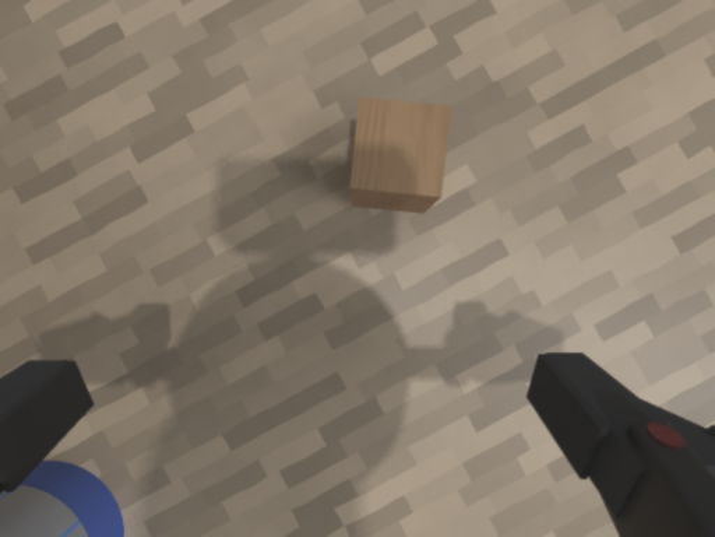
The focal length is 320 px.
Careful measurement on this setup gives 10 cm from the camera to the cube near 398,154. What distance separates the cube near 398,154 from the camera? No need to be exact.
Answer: 10 cm
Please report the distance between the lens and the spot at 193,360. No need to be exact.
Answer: 13 cm
